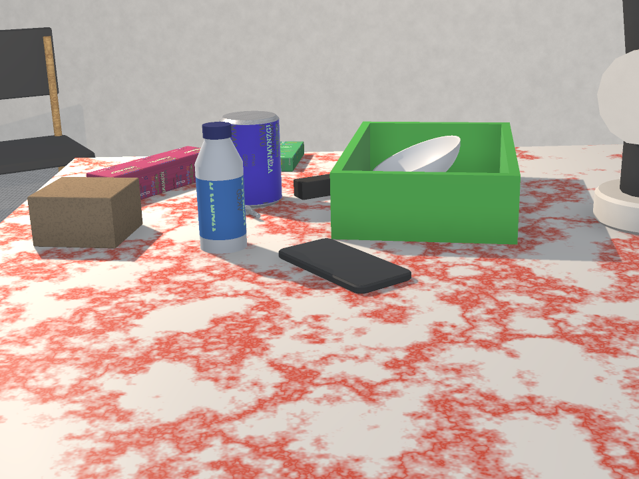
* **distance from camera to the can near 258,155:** 42.3 in.
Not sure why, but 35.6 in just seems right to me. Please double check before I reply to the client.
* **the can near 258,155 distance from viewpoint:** 42.3 in.
